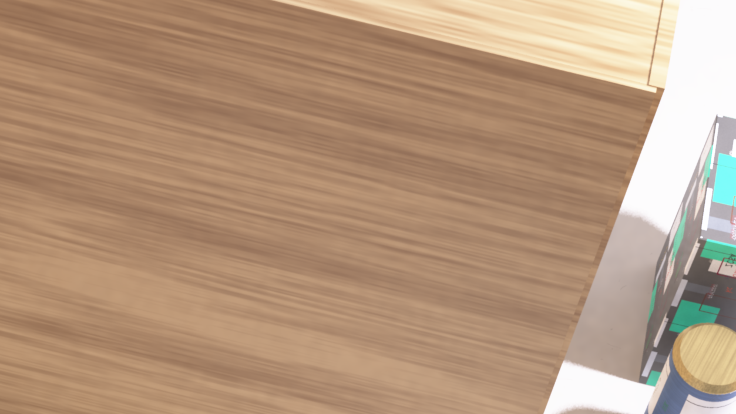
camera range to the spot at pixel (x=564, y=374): 2.02 metres
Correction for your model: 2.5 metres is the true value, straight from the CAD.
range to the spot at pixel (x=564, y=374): 2.5 metres
